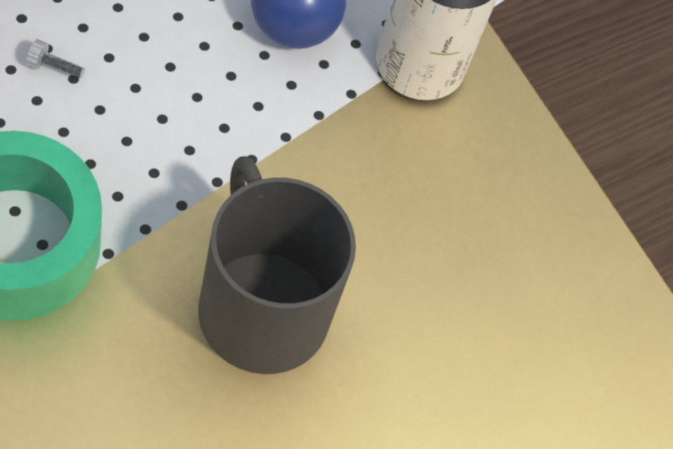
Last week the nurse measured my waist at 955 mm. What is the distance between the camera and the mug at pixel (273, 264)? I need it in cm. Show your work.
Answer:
Real size ≈ 8.3 cm
Edges: (208, 250), (341, 295)
Size in the image = √((341 − 208)² + (295 − 250)²) = 140 px
Focal length ≈ 1550 px
Distance = focal length × real size / size in the image = 1550 × 8.3 / 140 = 91.9 cm
